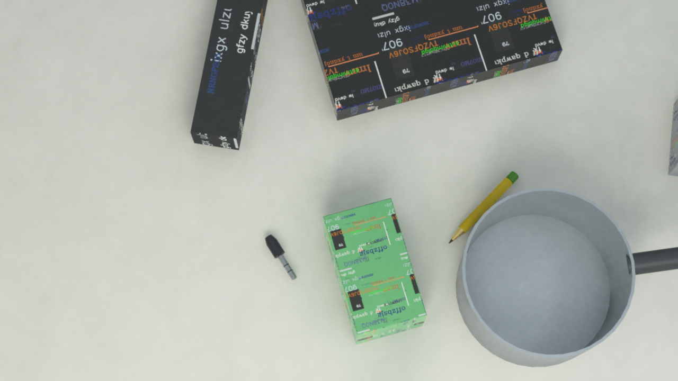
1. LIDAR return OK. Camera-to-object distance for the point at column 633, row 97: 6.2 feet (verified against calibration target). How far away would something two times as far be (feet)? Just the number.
12.4
